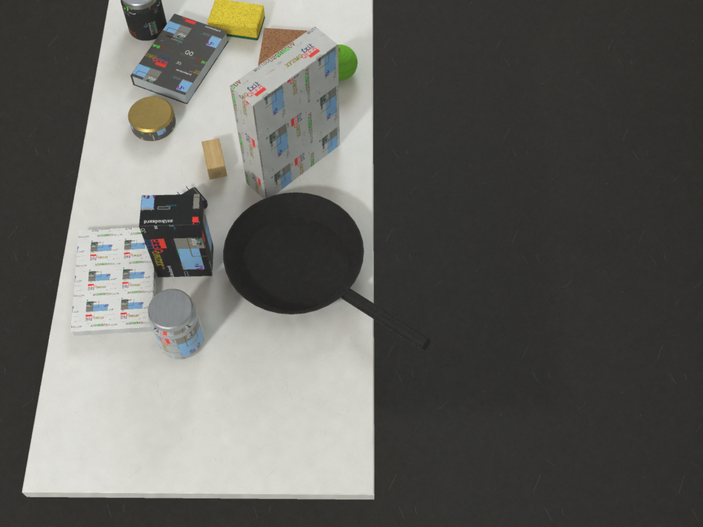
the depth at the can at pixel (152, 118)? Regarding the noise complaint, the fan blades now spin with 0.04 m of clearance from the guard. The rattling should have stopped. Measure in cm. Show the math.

Physical size ≈ 8.3 cm
Edge pixels: (131, 125), (173, 111)
Size in the image = √((173 − 131)² + (125 − 111)²) = 44 px
Focal length ≈ 970 px
Depth = focal length × physical size / size in the image = 970 × 8.3 / 44 = 183.0 cm
